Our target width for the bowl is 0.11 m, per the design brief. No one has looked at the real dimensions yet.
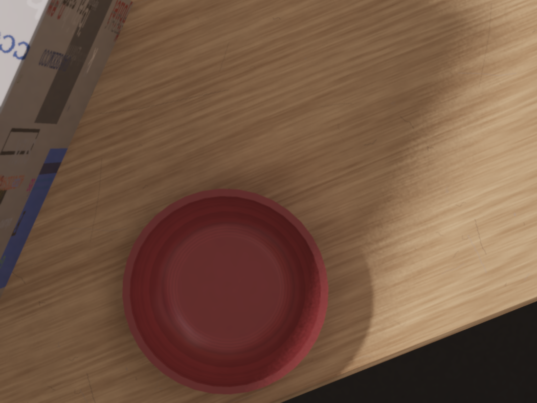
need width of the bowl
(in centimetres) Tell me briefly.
Close to 8.3 cm.
